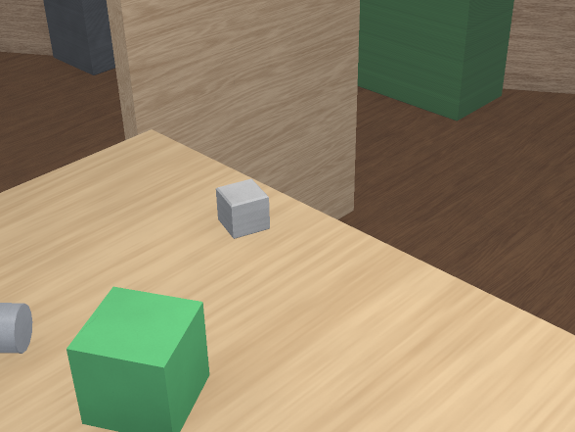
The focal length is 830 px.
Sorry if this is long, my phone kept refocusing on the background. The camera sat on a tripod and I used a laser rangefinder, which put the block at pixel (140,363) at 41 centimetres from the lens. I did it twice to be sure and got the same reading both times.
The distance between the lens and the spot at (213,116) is 171.4 centimetres.
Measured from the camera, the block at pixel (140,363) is 41 centimetres away.
